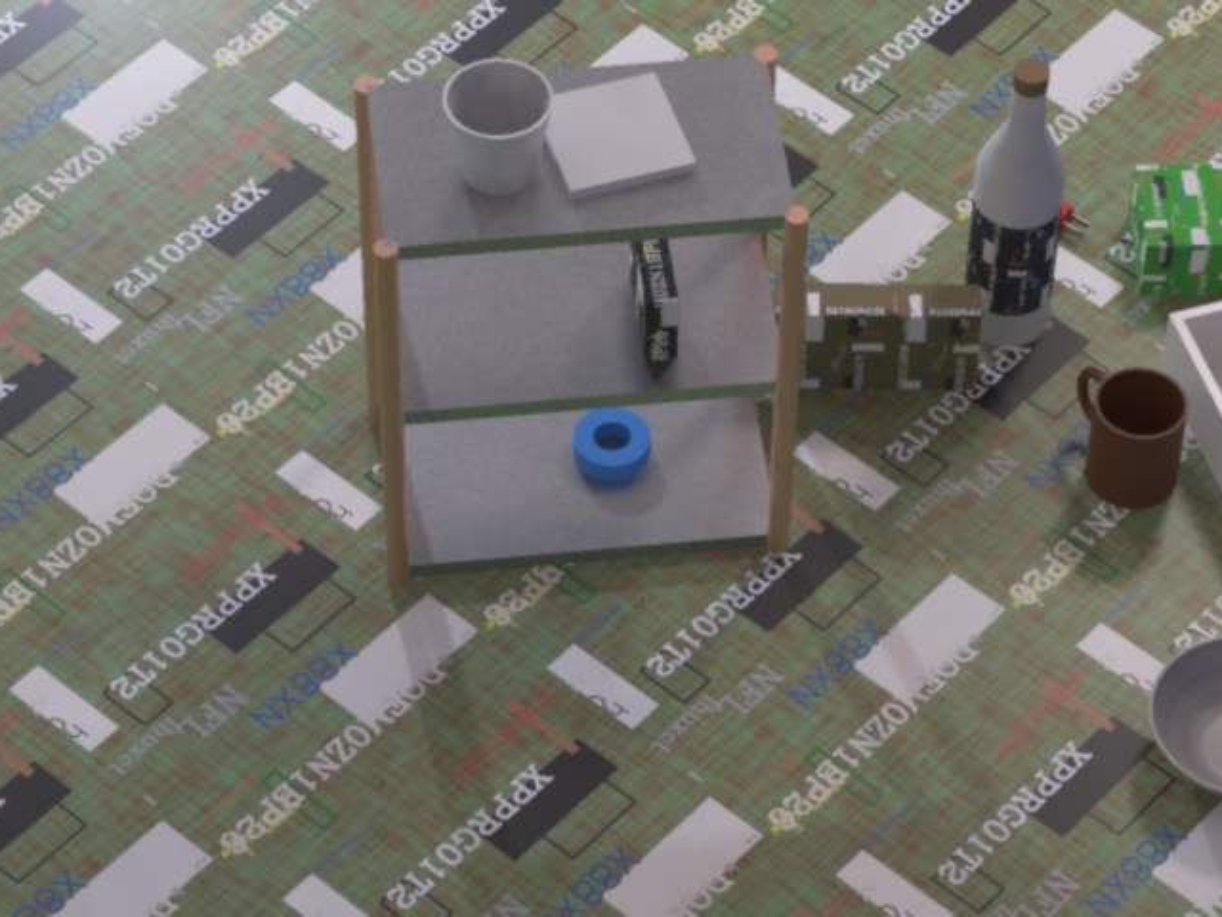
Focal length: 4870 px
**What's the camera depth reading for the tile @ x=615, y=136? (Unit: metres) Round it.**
3.8 m

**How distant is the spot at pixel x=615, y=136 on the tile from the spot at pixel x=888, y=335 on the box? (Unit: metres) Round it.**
0.4 m

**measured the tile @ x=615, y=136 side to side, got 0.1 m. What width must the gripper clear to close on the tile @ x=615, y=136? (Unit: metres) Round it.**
0.1 m

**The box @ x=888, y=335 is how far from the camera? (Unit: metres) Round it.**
4 m

